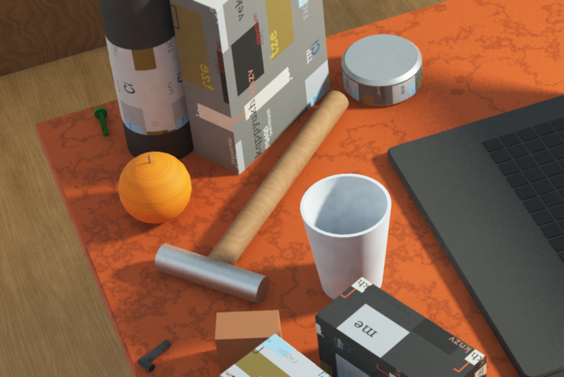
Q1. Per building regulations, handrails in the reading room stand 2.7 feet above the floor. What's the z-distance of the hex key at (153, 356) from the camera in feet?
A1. Roughly 4.9 feet.

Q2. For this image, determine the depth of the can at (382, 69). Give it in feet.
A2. Somewhere near 5.6 feet.

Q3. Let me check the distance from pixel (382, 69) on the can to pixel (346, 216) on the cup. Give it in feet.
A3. 0.8 feet

